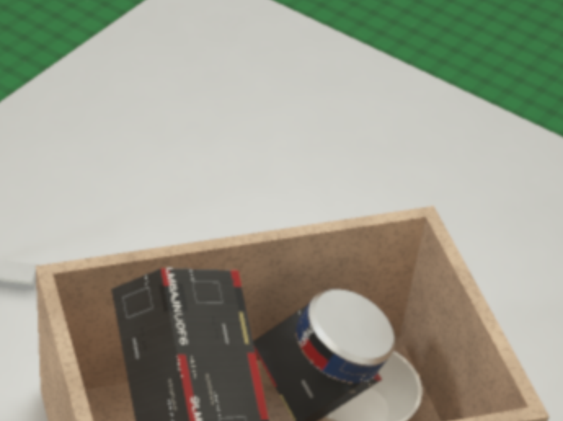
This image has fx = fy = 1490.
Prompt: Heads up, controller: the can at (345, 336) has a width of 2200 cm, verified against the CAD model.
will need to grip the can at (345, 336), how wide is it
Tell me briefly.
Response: 2200 cm can't be right. It looks like about 8.2 cm.

